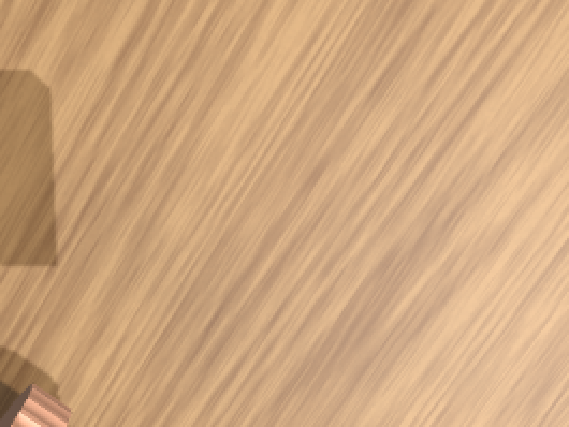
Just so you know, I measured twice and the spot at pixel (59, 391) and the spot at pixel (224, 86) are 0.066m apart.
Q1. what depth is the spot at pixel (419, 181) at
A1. About 0.207m

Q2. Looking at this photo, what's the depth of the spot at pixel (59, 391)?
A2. About 0.209m

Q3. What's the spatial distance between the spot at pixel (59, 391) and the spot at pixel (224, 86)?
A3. 0.066m

